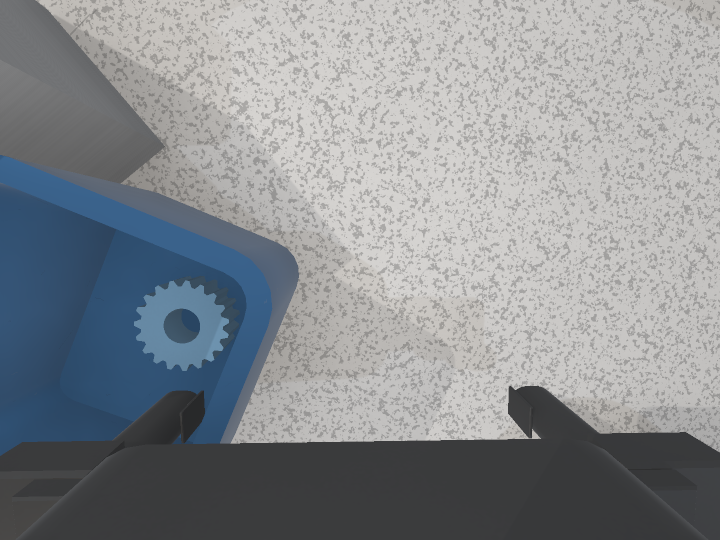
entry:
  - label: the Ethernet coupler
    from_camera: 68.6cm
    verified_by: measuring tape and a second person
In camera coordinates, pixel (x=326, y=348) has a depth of 15cm.
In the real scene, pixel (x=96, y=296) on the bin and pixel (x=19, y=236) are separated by 4.8cm, point to point.
